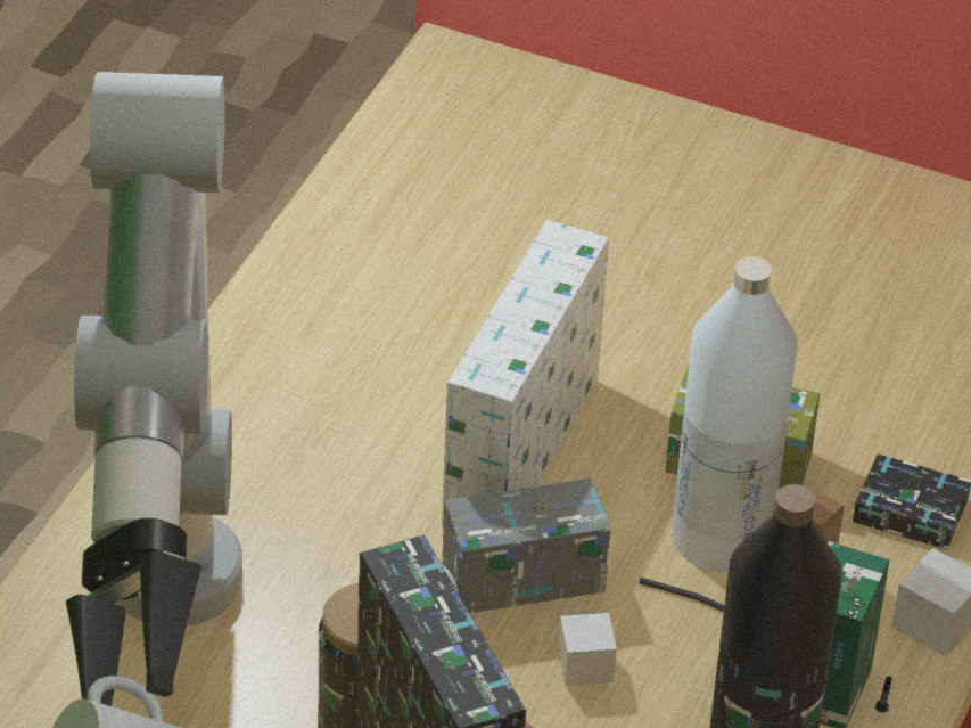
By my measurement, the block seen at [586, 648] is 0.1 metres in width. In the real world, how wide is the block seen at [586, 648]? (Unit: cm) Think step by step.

Physical size = 10.0 cm (your figure)
There's nothing to calculate: the width is 10.0 cm.
